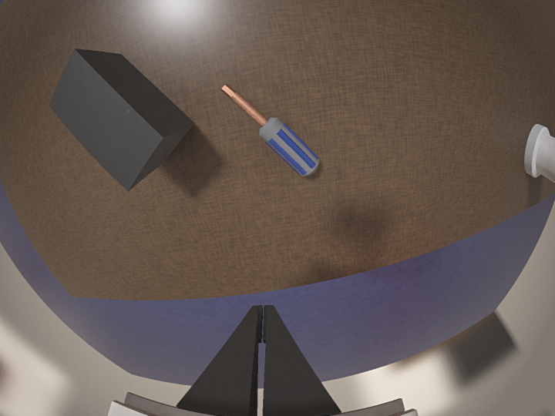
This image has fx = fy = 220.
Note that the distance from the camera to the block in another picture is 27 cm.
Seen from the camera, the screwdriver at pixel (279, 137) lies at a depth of 14.8 cm.
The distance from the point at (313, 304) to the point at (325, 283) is 28.7 cm.
